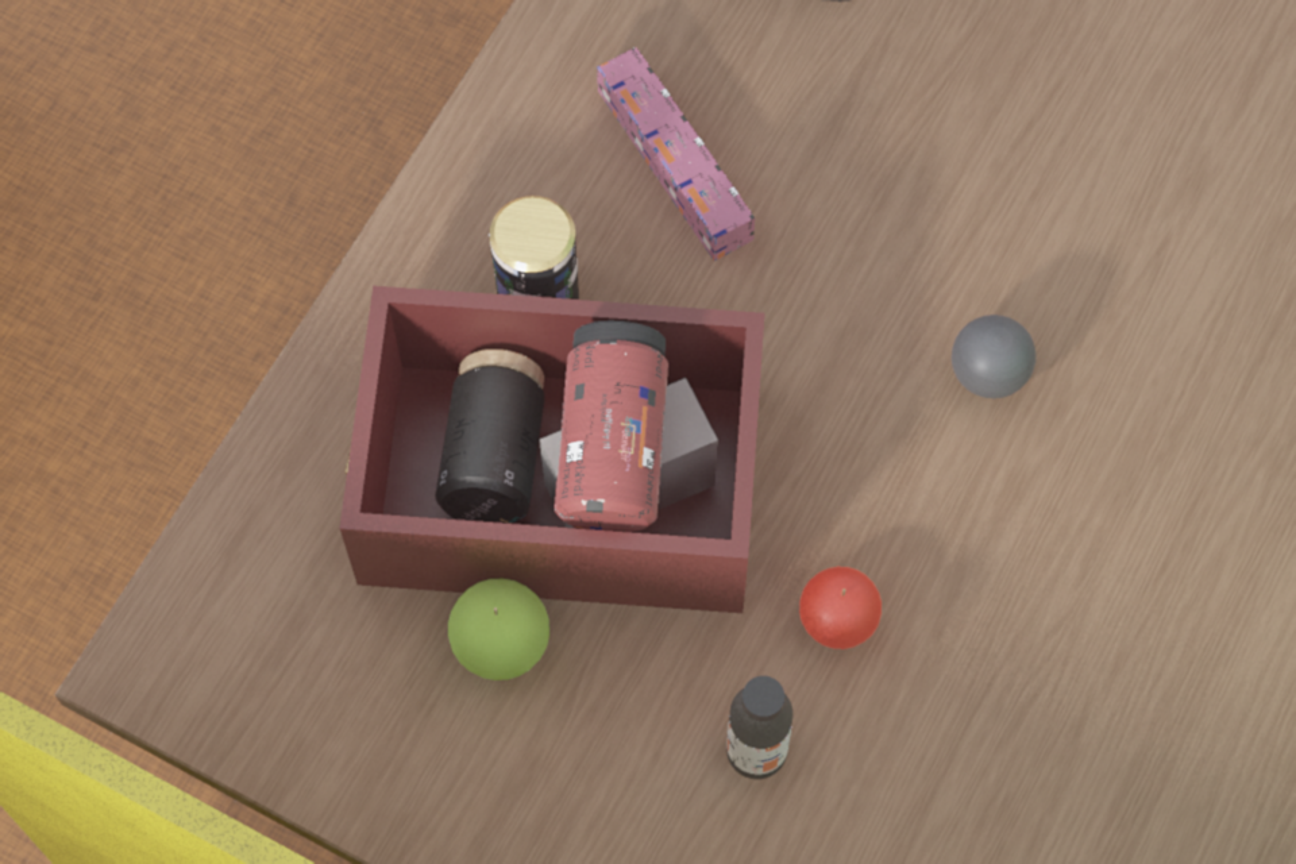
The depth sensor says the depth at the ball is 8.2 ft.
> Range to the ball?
8.2 ft
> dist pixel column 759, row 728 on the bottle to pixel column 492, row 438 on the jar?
1.3 ft
